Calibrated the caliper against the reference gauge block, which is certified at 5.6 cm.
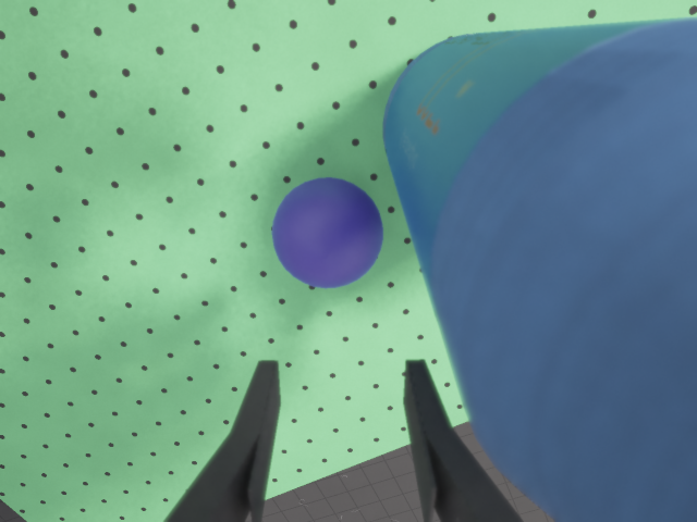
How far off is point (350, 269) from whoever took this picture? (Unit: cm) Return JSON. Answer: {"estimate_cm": 17.2}
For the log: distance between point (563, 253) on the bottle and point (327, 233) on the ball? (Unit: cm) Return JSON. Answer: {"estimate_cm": 12.5}
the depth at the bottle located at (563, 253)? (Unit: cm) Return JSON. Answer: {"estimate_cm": 4.3}
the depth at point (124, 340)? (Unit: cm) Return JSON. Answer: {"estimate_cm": 23.3}
